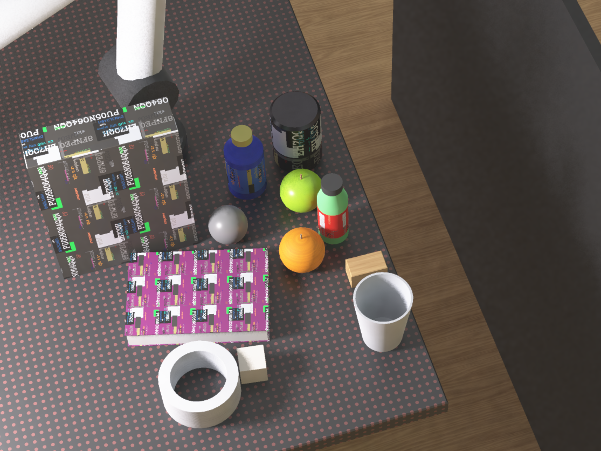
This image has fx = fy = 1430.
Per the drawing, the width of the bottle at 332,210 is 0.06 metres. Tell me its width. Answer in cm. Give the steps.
Actual size = 6.0 cm (as stated)
There's nothing to calculate: the width is 6.0 cm.
